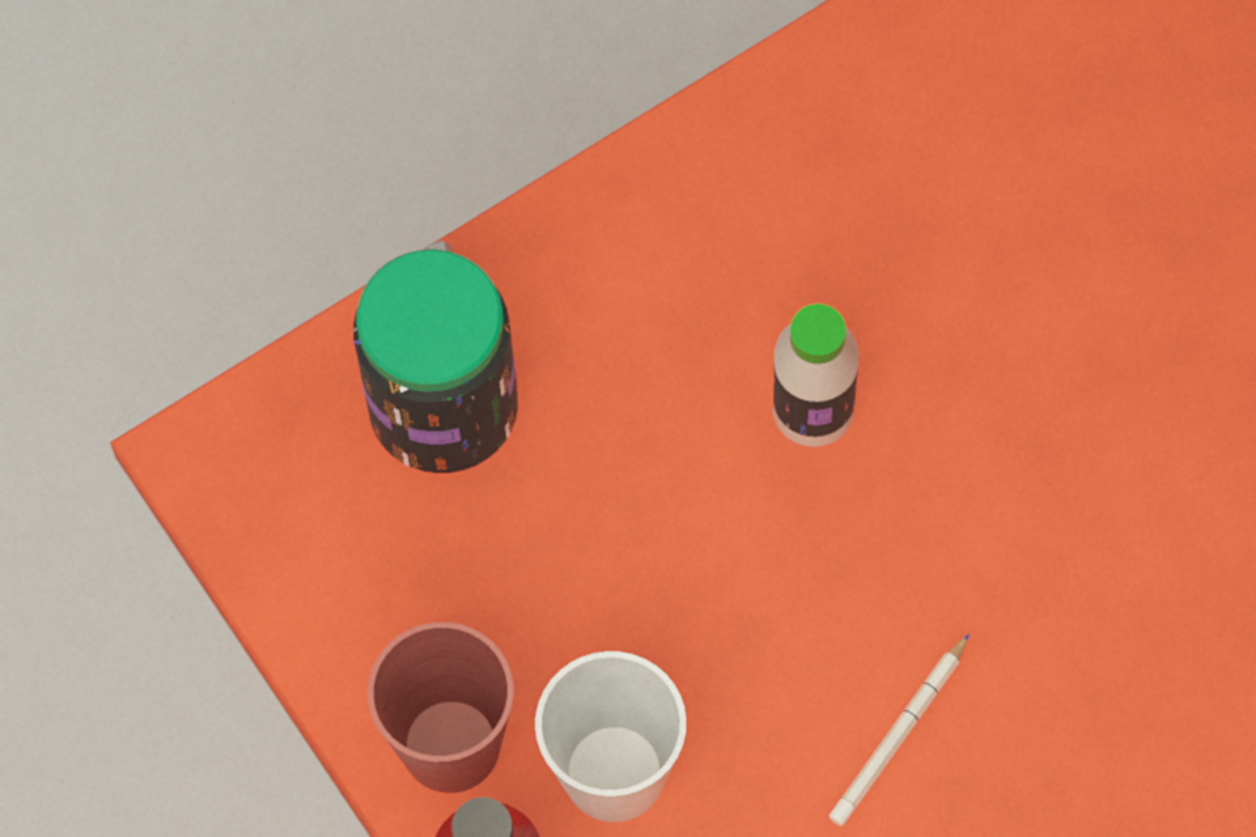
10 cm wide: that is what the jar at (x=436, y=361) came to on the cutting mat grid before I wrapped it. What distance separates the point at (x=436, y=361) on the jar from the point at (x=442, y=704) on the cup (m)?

0.24 meters

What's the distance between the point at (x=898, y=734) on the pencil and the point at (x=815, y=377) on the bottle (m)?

0.24 meters

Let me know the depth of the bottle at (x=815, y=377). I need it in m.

2.94 meters

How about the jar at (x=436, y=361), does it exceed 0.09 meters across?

Yes

